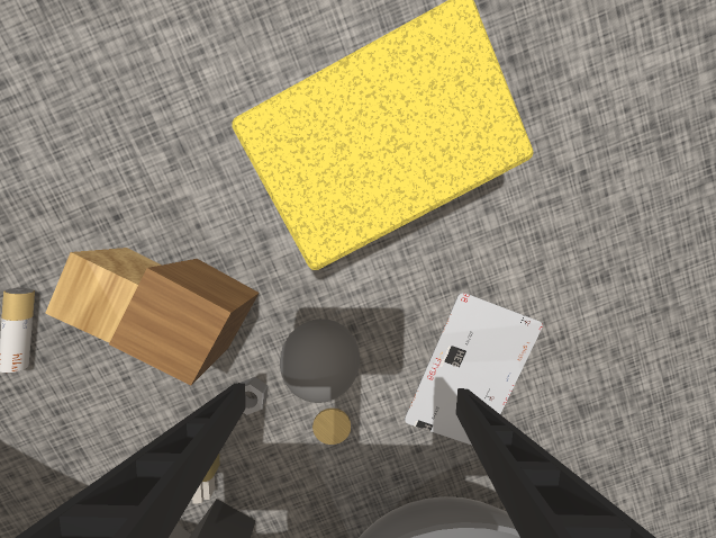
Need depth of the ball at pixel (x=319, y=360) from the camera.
approximately 12 centimetres
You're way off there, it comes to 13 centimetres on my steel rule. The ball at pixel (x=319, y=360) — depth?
13 centimetres
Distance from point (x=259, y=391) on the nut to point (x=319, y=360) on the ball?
approximately 6 centimetres
